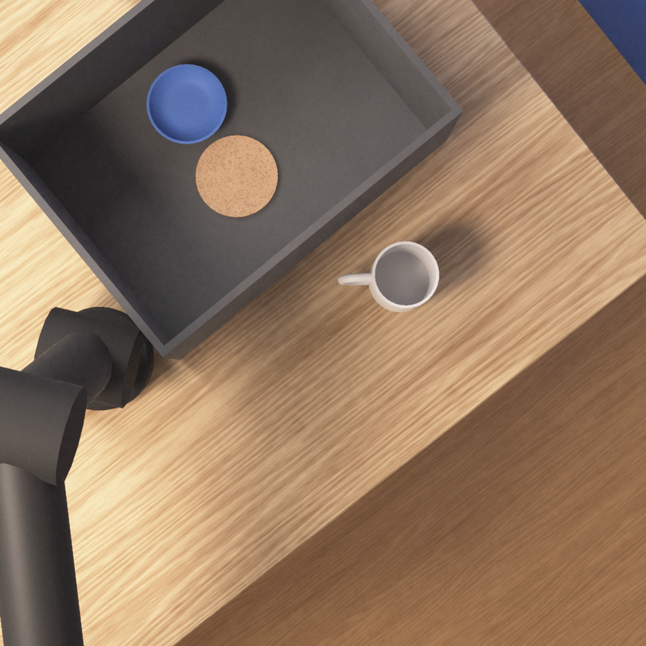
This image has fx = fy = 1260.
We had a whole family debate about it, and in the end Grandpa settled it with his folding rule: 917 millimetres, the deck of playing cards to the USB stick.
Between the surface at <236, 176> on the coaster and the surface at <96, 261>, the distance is 227 millimetres.
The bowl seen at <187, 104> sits 1467 millimetres from the camera.
